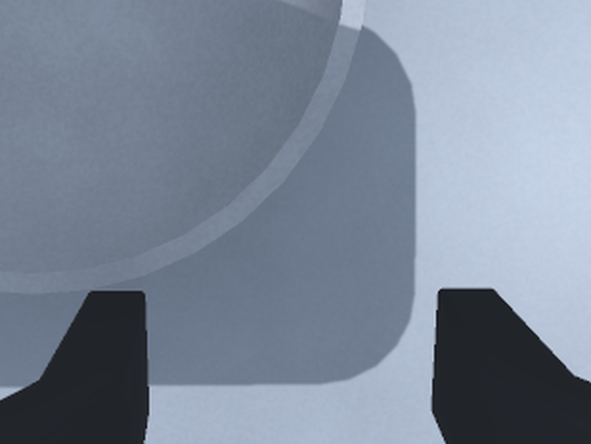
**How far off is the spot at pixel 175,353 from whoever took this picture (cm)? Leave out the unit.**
15.9

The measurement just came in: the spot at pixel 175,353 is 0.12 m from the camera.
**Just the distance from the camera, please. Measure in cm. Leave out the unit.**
12

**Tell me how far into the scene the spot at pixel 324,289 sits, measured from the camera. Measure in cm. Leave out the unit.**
11.9

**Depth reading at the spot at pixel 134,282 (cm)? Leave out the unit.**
11.7

